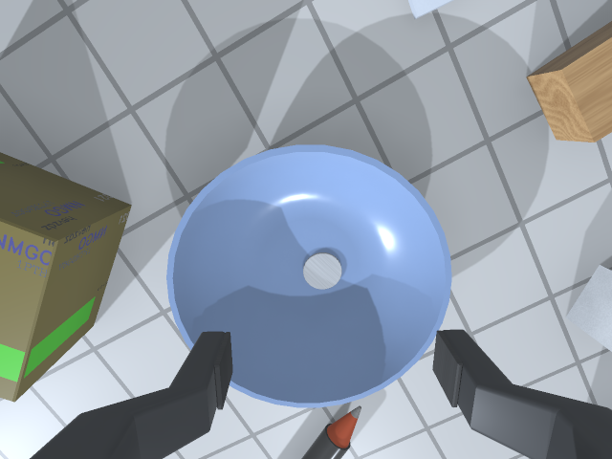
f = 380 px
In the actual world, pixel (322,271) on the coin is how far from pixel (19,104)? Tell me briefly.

About 178 millimetres, straight-line.

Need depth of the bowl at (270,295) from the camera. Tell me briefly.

216 millimetres from the camera.

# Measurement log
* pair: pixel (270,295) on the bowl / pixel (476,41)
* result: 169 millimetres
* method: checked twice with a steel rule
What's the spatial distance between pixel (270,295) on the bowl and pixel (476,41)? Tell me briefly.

It's 169 millimetres.

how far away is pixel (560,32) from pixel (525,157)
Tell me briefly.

It comes to 61 millimetres.

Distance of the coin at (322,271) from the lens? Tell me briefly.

That's 210 millimetres.

